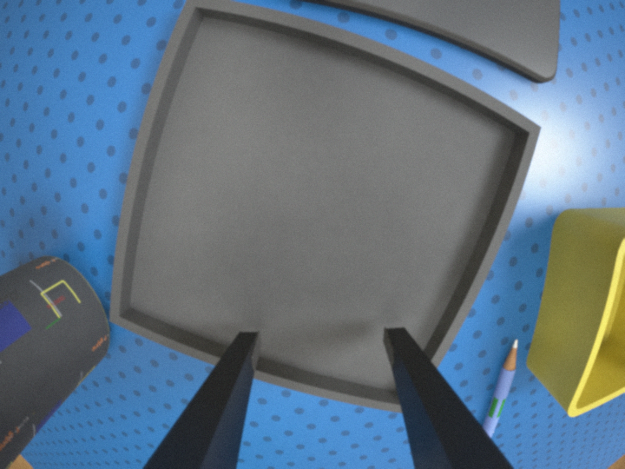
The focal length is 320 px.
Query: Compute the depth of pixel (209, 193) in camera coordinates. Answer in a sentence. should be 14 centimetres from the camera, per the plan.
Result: The depth is 11.9 centimetres.
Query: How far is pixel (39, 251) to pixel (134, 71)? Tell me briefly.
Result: approx 10.8 centimetres
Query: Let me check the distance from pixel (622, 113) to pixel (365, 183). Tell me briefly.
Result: Just about 15.9 centimetres.
